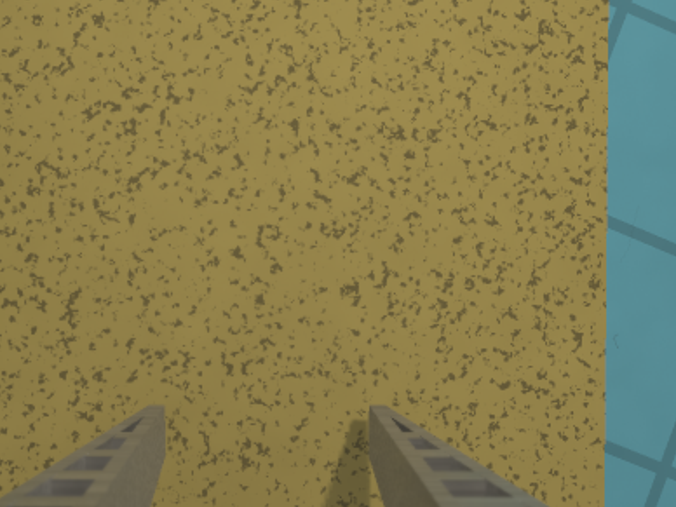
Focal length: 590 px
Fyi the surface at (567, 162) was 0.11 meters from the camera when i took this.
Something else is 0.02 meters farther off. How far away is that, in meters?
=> 0.13 meters
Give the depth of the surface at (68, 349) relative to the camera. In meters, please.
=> 0.093 meters
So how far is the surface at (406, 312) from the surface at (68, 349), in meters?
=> 0.058 meters
